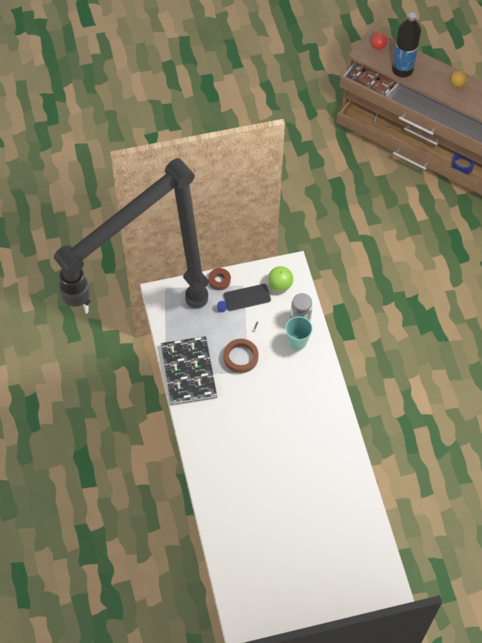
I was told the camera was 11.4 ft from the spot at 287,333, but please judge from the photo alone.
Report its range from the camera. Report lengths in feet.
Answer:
About 12.5 ft
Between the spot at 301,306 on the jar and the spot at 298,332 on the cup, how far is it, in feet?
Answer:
About 0.3 ft
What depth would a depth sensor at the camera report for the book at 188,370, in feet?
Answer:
About 12.5 ft
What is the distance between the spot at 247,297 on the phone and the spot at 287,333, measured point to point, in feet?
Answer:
About 0.7 ft
